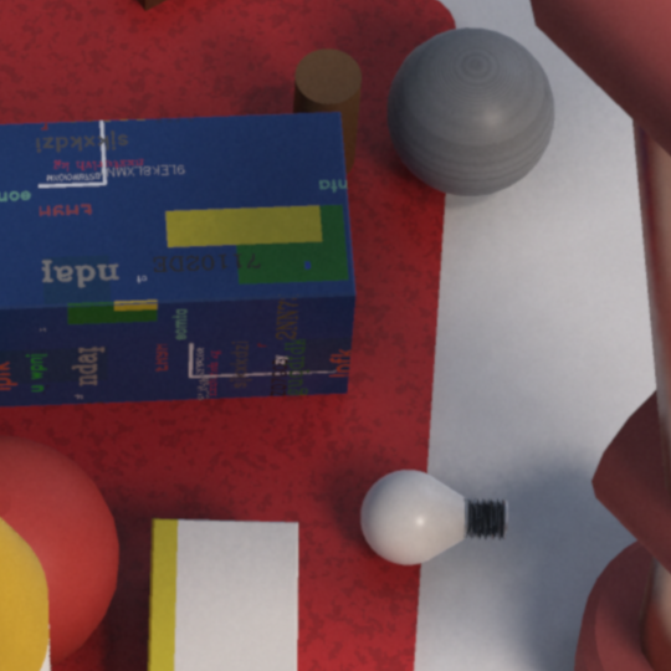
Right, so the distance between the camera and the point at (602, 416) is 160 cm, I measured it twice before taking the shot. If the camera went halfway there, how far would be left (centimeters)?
80 cm
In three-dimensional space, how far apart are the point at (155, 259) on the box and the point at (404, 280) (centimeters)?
Approximately 11 cm
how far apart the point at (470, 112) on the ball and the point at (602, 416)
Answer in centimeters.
Approximately 11 cm
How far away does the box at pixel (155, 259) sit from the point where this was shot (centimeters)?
Approximately 154 cm
